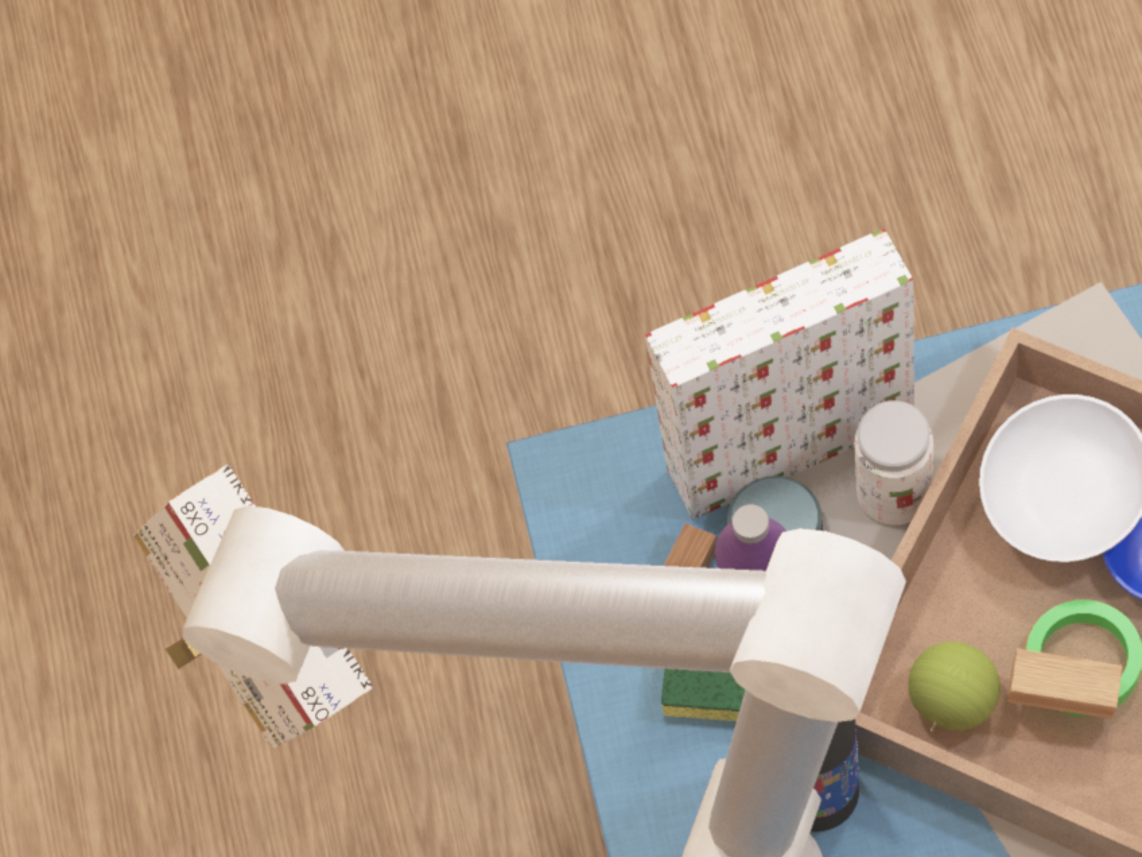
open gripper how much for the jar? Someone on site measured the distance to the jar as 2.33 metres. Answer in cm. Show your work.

Distance from the camera = 233.0 cm (from the question)
Endpoints: (855, 462), (932, 462)
Size in the image = 932 - 855 = 77 px
Focal length ≈ 3520 px
Real size = distance from the camera * size in the image / focal length = 233.0 * 77 / 3520 = 5.1 cm
